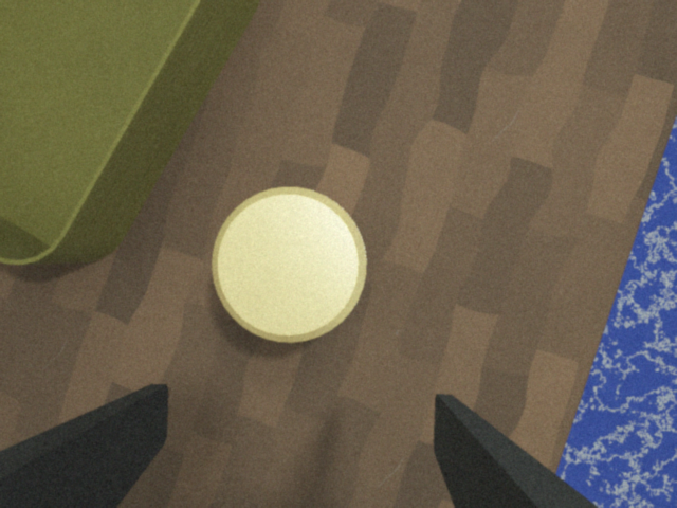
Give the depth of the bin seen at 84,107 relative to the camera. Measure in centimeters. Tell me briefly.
About 32.9cm from the camera.
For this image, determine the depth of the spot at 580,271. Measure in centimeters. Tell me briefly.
Estimated at 31.8cm.
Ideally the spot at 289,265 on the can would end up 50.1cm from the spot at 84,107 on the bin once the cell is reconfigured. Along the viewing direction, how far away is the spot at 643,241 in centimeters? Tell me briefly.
106cm or so.
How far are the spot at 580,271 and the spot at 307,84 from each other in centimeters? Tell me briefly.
Straight line: 23cm.
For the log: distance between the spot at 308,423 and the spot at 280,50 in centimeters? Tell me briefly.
Roughly 26.5cm in a straight line.
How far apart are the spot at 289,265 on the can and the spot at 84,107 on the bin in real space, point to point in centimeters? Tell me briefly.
Roughly 22.3cm.
